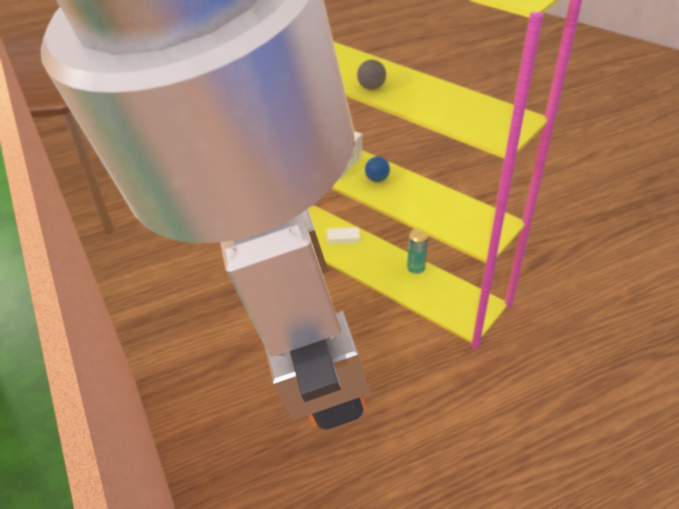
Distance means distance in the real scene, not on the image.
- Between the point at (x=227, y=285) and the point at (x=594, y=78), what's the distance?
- 1739 mm
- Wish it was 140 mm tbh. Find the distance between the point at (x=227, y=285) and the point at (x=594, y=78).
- 1739 mm
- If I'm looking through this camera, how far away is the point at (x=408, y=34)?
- 3030 mm
